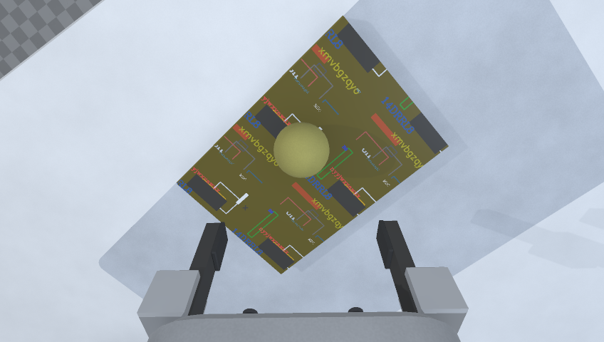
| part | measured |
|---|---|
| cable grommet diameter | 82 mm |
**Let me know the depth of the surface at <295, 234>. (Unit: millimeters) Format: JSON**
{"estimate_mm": 270}

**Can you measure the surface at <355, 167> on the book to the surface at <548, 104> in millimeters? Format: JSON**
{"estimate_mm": 153}

